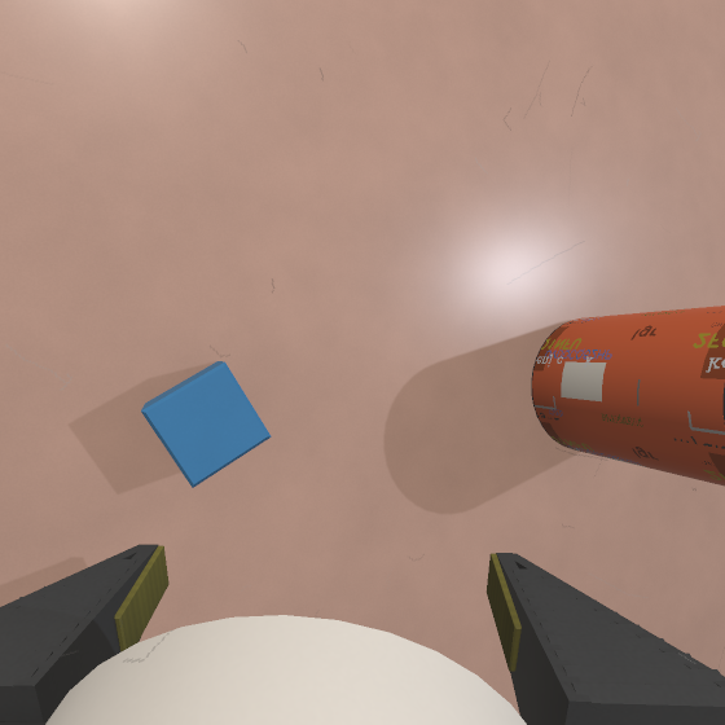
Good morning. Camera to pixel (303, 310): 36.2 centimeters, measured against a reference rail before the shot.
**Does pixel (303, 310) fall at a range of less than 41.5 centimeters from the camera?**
yes

